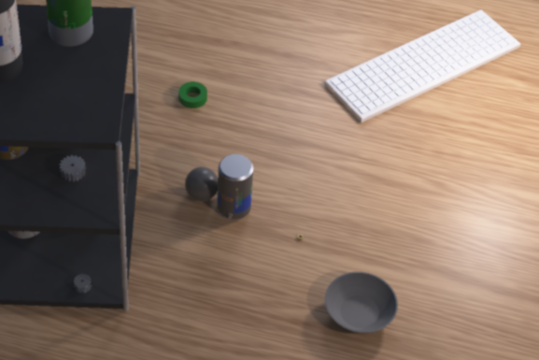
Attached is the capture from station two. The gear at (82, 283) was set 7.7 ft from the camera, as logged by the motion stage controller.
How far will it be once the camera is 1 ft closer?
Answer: 6.7 ft.
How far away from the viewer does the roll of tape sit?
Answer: About 8.9 ft.
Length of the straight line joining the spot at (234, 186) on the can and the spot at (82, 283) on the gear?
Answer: About 1.1 ft.
